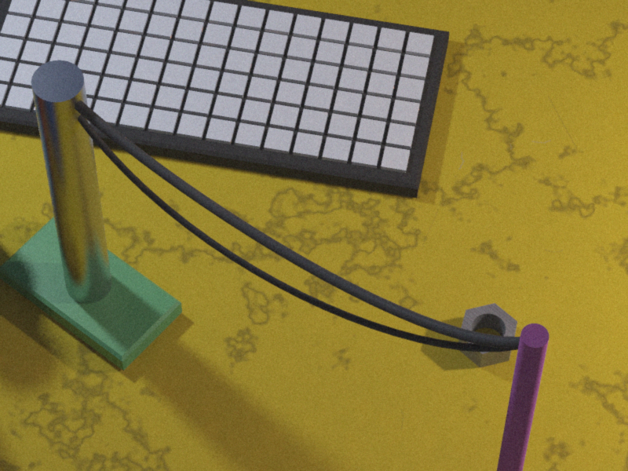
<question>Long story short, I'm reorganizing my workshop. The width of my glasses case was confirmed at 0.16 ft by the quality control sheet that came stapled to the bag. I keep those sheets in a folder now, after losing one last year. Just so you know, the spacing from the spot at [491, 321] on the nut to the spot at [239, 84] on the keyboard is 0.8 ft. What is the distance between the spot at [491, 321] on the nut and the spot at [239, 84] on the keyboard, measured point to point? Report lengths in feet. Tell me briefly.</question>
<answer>According to the information above, 0.8 ft.</answer>
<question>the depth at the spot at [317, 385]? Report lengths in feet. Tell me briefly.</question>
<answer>4.3 ft.</answer>
